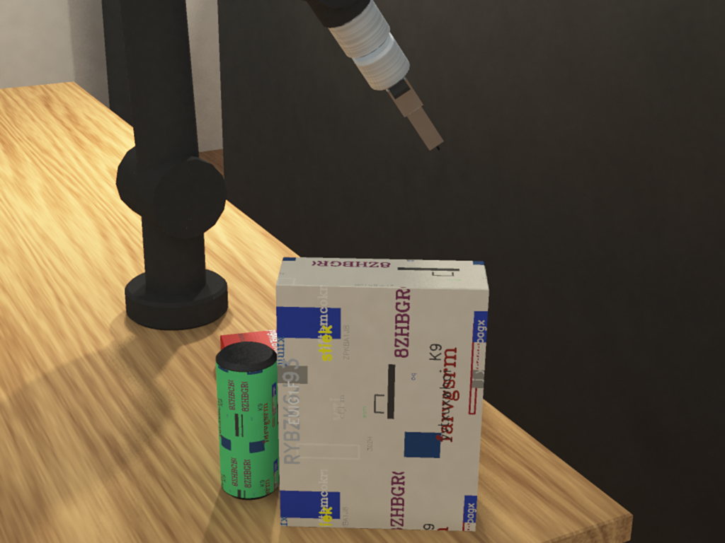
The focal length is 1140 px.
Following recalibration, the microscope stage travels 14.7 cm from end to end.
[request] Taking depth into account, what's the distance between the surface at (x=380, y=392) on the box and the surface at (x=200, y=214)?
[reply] Around 45.9 cm.
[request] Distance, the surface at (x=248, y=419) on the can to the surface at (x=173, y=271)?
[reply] roughly 39.5 cm
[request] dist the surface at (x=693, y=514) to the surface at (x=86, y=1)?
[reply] ~318 cm
